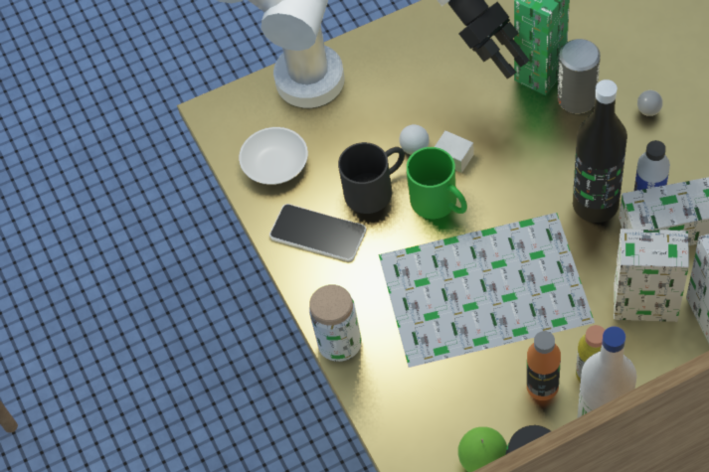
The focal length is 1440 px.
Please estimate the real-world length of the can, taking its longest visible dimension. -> About 0.13 meters.
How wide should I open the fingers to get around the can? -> That'd be about 0.06 meters.
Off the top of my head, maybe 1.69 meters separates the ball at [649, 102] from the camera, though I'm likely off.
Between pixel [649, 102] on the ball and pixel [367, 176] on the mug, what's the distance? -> Around 0.48 meters, point to point.
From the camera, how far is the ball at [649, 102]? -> 2.38 meters or so.
